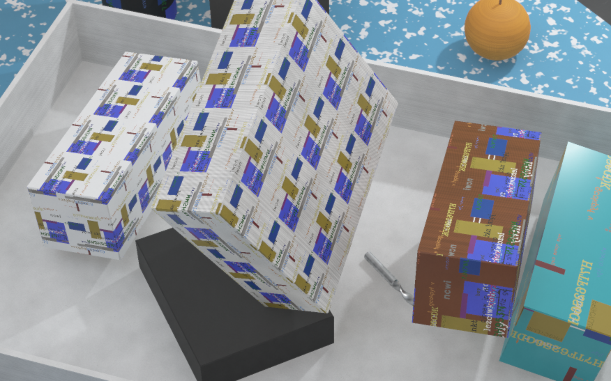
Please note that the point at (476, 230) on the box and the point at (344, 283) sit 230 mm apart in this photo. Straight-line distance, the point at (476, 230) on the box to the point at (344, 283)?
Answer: Between the point at (476, 230) on the box and the point at (344, 283), the distance is 230 mm.
